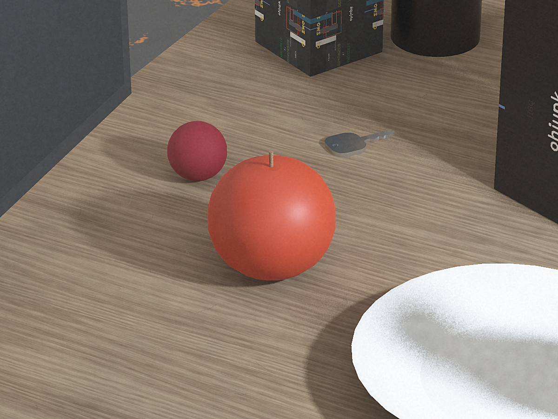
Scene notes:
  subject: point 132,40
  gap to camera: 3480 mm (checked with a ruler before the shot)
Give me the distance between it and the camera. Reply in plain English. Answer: 3480 mm, going by the figure you gave.
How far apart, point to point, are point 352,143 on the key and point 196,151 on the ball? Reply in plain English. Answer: It comes to 132 mm.
